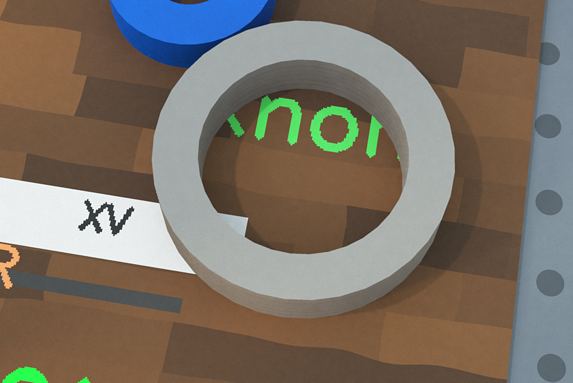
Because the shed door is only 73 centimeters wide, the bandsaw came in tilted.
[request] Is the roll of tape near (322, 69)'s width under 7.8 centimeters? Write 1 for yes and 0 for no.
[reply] 0
